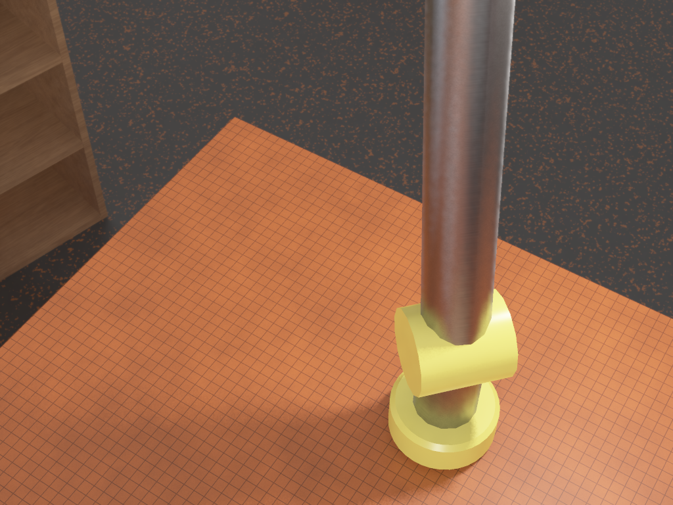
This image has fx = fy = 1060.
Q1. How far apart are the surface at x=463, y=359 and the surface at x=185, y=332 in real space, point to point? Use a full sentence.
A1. The direct distance between the surface at x=463, y=359 and the surface at x=185, y=332 works out to 27.7 centimetres.

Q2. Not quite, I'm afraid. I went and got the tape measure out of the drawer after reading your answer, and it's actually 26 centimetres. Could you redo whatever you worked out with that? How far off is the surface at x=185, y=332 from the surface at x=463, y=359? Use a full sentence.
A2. The straight-line distance between the surface at x=463, y=359 and the surface at x=185, y=332 is 26 centimetres.

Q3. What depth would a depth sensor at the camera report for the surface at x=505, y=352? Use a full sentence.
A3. The range from the camera to the surface at x=505, y=352 is 68.6 centimetres.

